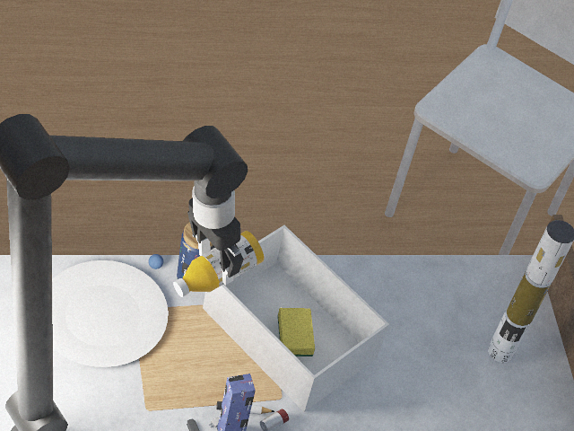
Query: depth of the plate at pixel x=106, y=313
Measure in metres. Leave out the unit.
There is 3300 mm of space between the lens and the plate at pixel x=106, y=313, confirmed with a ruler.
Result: 3.3
